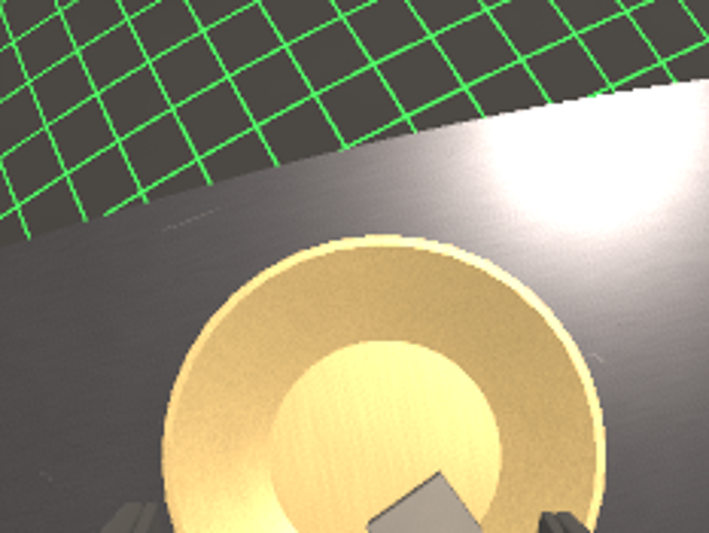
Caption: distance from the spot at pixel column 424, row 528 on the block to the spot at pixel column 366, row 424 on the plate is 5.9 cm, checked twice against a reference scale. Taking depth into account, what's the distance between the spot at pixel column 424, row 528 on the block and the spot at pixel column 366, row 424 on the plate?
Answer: 5.9 cm
